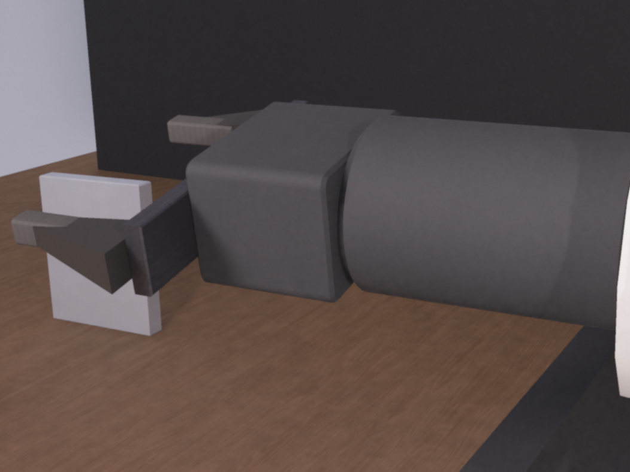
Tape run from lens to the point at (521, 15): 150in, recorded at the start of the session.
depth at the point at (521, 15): 150in.
